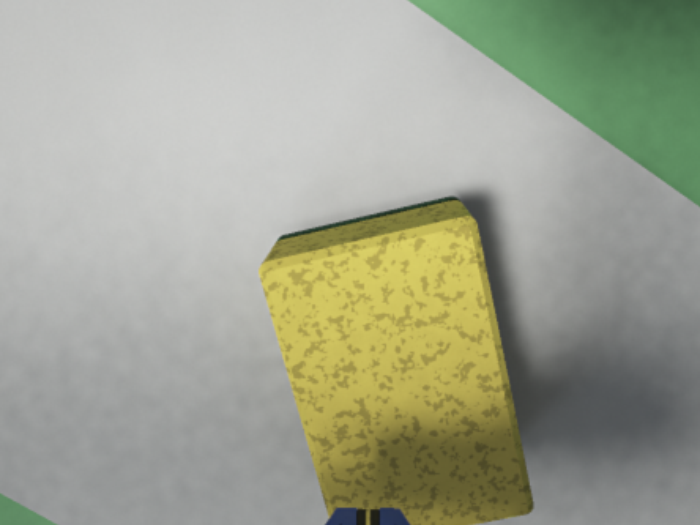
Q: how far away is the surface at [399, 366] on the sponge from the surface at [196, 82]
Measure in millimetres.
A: 98mm
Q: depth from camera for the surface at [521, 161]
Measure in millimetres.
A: 182mm
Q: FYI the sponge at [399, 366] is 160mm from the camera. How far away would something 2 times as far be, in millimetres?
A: 320mm
